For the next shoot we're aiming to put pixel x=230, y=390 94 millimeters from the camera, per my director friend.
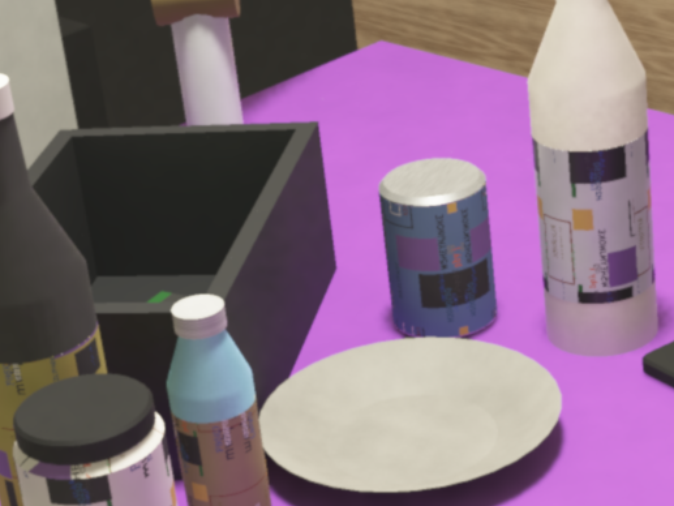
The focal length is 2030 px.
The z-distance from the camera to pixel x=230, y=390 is 1151 millimeters.
